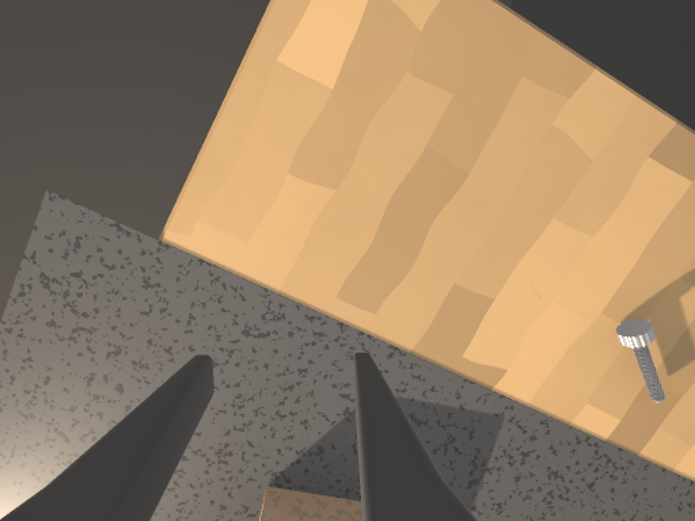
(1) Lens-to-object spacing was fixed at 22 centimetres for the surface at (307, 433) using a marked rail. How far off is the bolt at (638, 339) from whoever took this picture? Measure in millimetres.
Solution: 200
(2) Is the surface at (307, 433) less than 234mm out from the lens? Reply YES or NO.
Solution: YES
